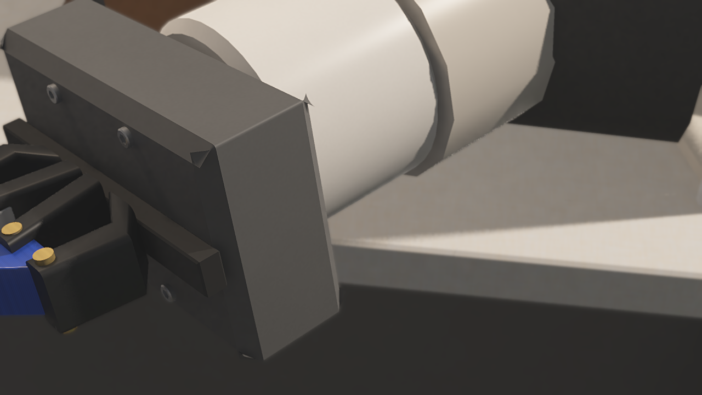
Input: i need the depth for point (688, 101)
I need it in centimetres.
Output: 32.5
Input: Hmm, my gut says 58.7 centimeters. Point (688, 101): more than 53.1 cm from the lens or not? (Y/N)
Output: N
